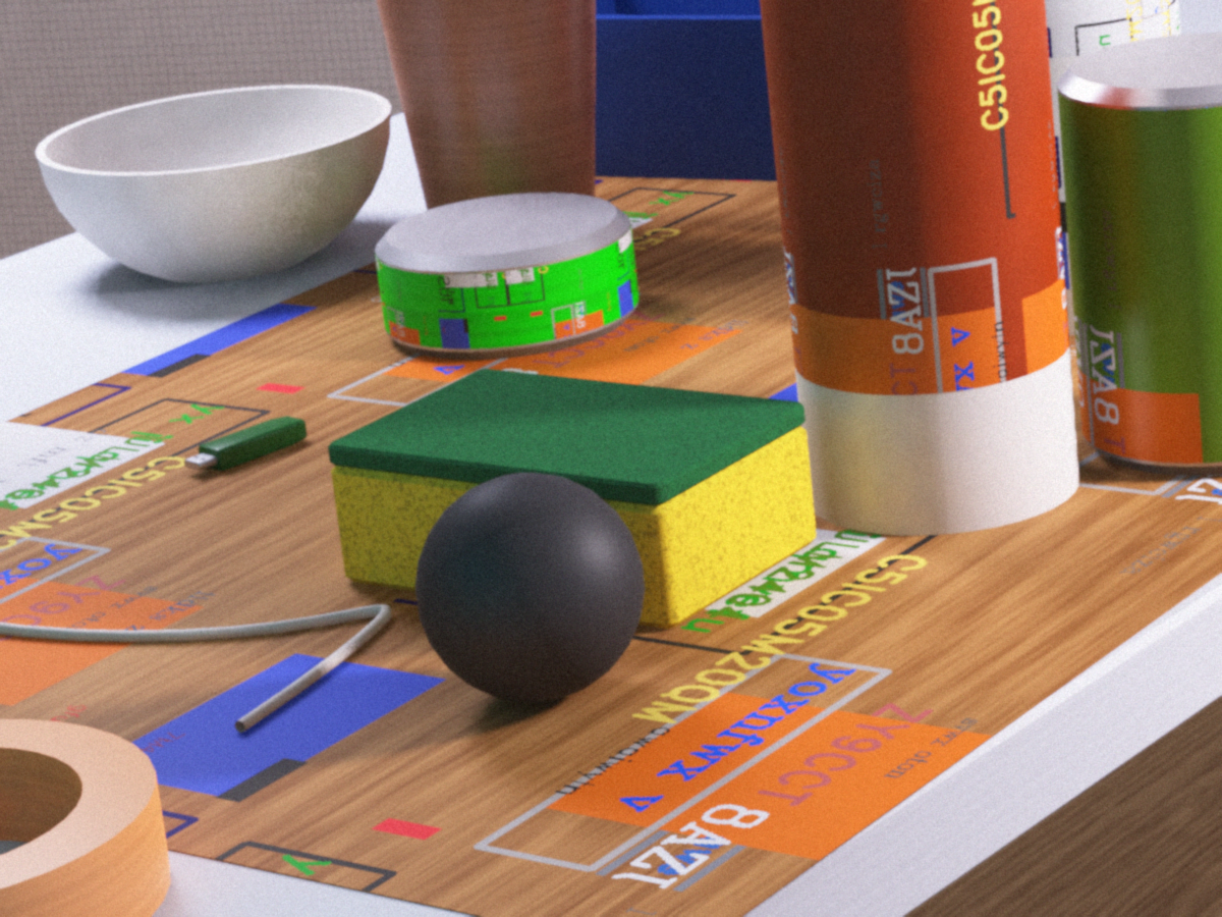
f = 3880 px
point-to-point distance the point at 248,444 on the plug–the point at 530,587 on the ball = 26.3 centimeters.
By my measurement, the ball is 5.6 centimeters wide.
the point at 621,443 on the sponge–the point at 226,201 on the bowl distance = 35.7 centimeters.
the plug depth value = 118 centimeters.
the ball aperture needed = 5.6 centimeters.
